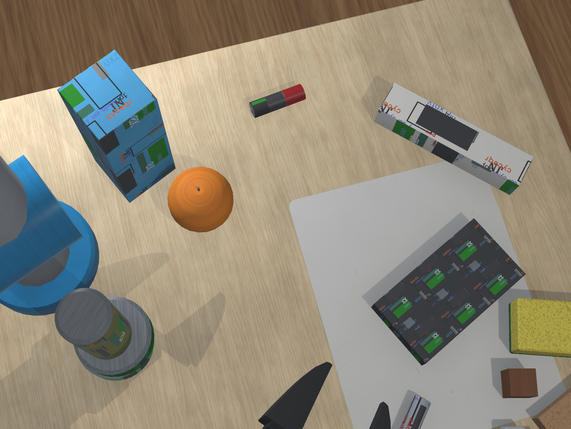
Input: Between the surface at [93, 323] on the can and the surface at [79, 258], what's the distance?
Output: Estimated: 20.4 centimeters.
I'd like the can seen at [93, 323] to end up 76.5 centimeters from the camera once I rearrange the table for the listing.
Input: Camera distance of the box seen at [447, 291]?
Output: Looks like 93.6 centimeters.
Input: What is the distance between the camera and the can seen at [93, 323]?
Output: Close to 73.1 centimeters.
